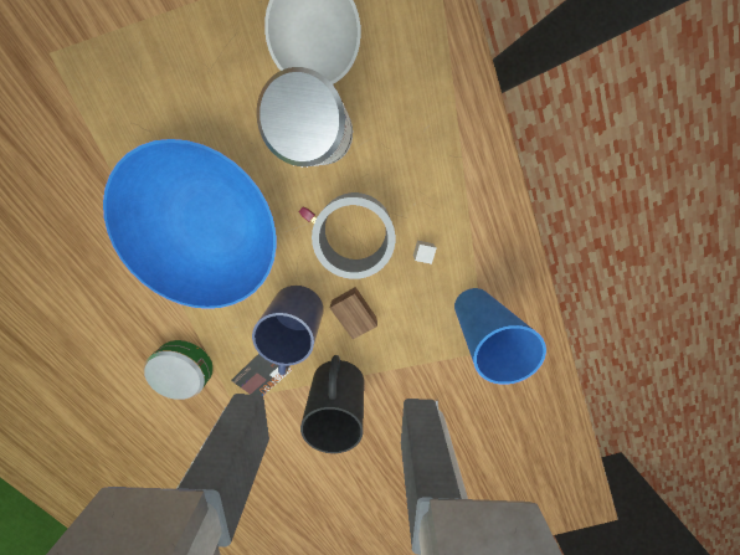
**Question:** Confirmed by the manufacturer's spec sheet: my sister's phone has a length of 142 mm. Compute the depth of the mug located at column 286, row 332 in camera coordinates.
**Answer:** 405 mm.

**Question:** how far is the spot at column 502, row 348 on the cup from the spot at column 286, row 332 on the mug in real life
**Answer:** 277 mm.

